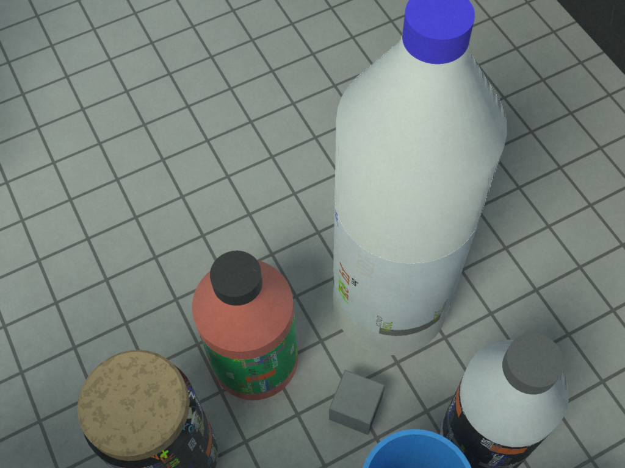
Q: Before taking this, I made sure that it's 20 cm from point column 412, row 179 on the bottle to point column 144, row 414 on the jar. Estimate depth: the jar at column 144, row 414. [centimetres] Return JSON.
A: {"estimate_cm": 45.6}
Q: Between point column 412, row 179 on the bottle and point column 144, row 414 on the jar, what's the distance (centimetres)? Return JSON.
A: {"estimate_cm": 20}
